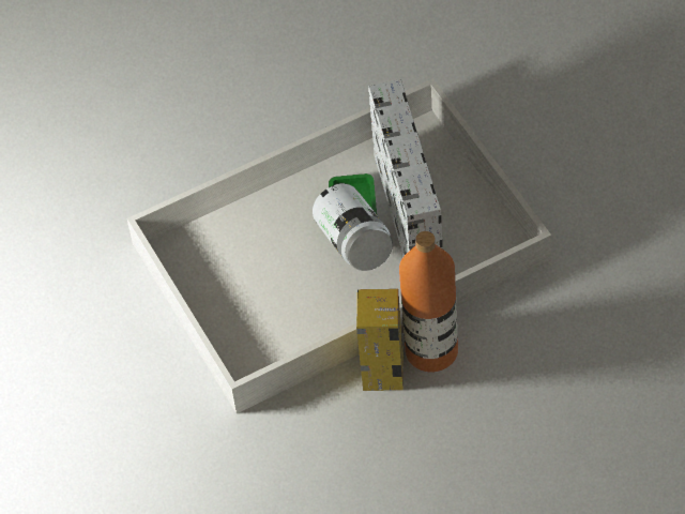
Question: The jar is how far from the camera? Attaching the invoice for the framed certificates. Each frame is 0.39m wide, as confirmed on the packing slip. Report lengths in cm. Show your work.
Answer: Real size ≈ 8.6 cm
Endpoints: (332, 243), (372, 211)
Size in pixels = √((372 - 332)² + (243 - 211)²) = 51 px
Focal length ≈ 2310 px
Distance from the camera = focal length · real size / size in pixels = 2310 · 8.6 / 51 = 389.5 cm
